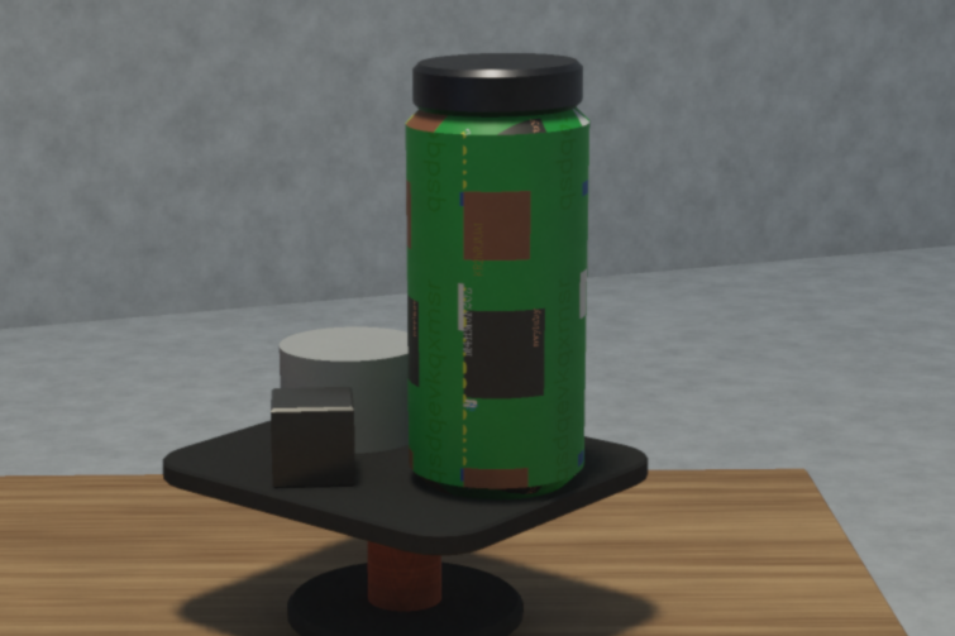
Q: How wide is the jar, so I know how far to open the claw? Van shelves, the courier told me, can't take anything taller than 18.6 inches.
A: 2.4 inches
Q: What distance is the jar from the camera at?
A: 26.9 inches
